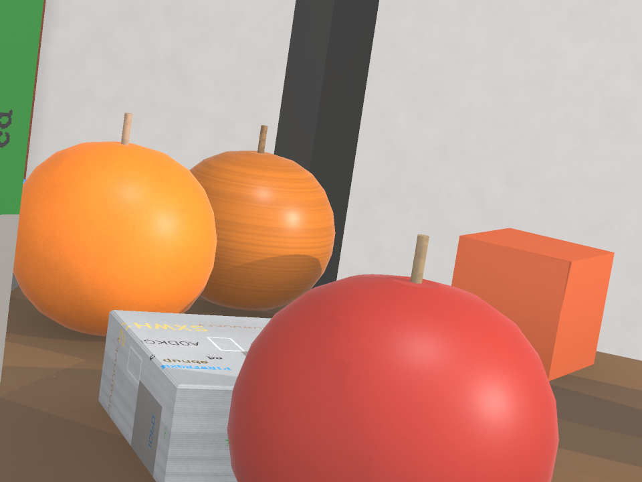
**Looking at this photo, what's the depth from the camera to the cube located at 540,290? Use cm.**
51.6

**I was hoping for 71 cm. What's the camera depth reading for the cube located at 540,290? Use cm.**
51.6

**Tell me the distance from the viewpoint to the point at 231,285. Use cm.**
53.2

